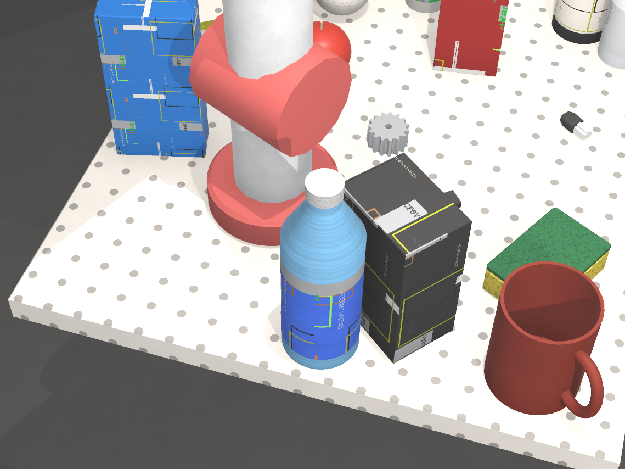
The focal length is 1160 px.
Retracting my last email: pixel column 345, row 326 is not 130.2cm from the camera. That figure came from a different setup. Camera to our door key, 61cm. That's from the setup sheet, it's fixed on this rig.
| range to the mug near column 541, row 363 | 91.8cm. |
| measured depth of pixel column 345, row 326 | 96.6cm. |
